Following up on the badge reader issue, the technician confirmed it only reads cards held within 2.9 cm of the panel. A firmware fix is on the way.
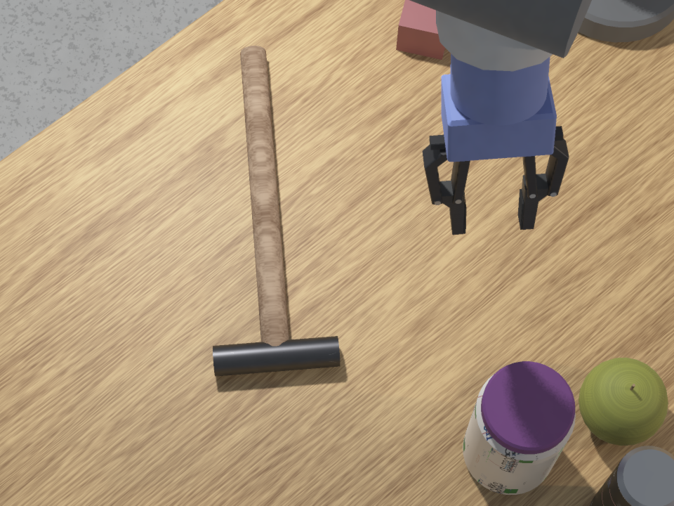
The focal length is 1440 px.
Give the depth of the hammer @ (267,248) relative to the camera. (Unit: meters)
Roughly 1.295 m.
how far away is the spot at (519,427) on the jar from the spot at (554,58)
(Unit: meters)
Roughly 0.44 m.
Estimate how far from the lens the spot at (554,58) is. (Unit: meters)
Roughly 1.407 m.
